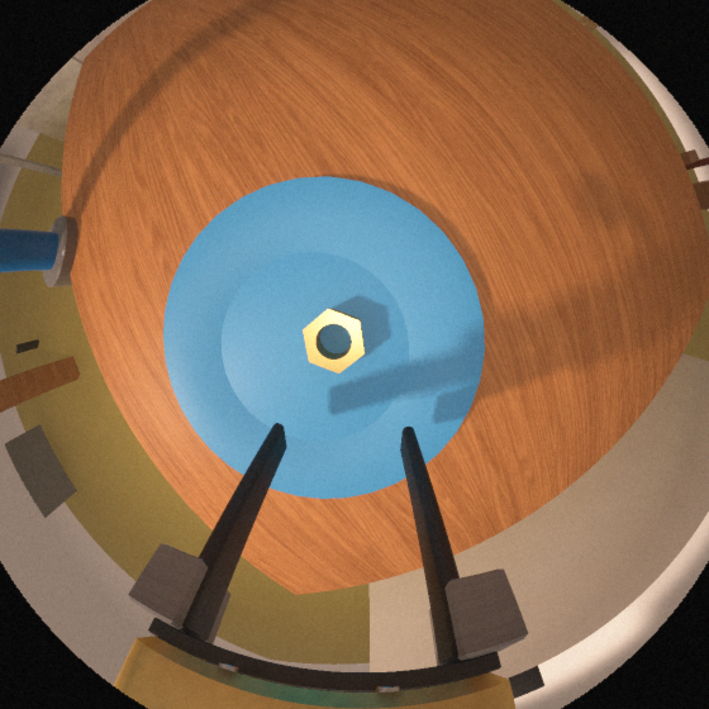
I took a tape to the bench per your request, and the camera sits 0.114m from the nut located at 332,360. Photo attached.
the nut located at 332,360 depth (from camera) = 0.114m.
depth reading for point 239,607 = 1.058m.
